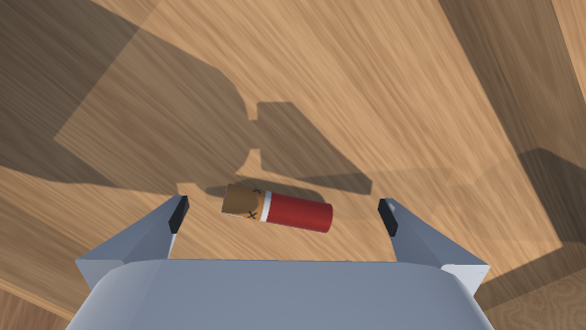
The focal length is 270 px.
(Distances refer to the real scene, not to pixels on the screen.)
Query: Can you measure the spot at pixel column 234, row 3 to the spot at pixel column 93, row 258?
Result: Approximately 93 millimeters.
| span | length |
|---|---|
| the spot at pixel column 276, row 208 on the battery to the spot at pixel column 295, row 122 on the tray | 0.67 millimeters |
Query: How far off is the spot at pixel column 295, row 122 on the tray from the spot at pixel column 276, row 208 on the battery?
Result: I think there's been a mix-up: it looks like 38 millimeters, not 0.67 millimeters.
